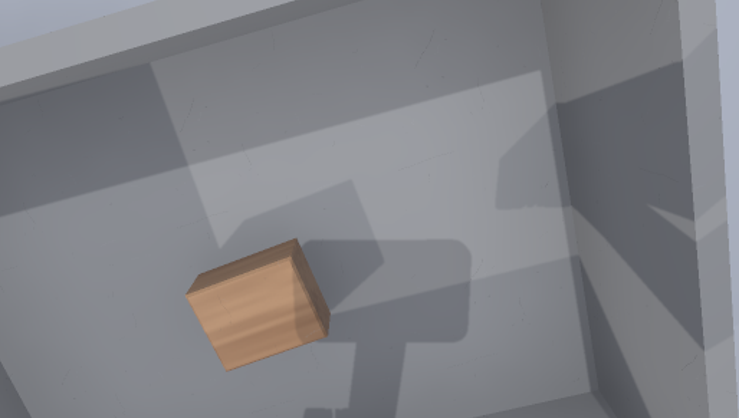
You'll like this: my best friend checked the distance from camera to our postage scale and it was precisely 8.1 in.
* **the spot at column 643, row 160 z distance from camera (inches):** 5
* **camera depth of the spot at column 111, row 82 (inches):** 7
